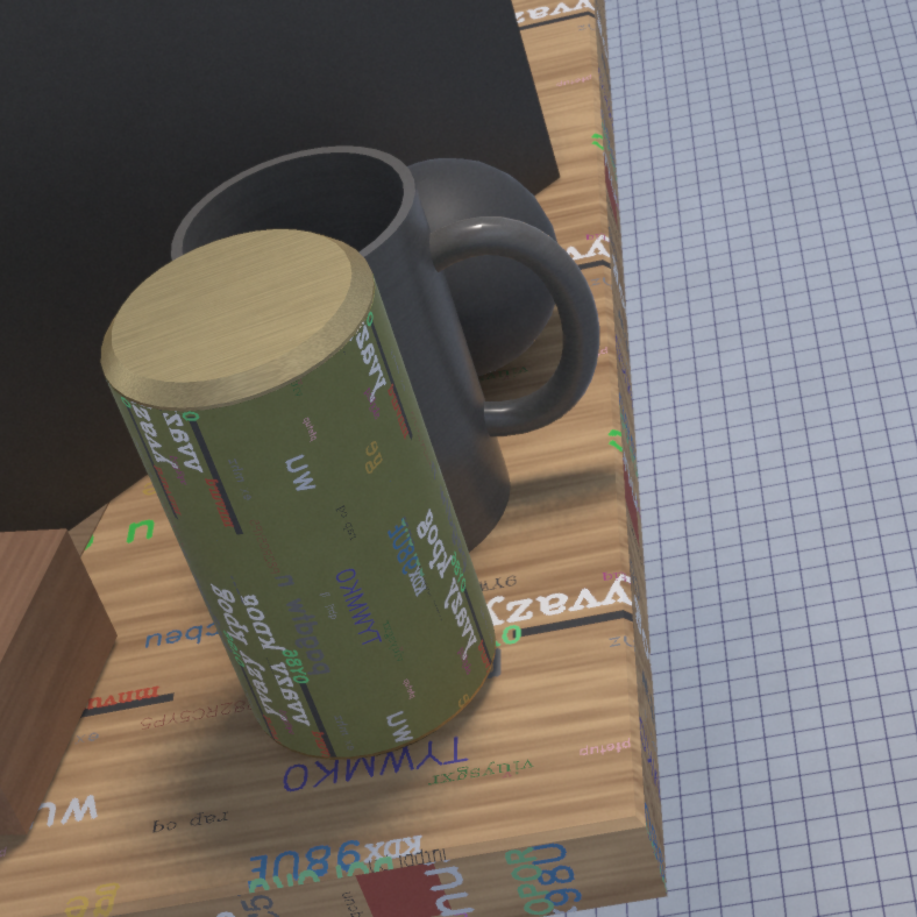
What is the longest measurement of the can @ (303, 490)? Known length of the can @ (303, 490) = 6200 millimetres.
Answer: That 6200 millimetres doesn't fit this picture. I'd estimate 132 millimetres.
